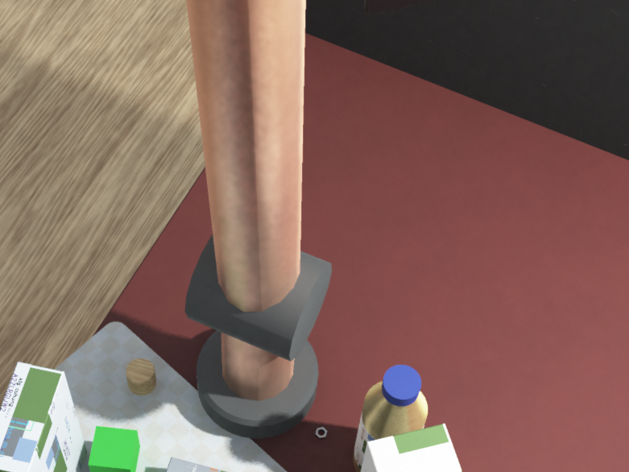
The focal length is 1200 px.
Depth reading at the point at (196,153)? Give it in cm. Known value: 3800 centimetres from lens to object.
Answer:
About 227.6 centimetres, going by the photo. Is 3800 centimetres a typo?
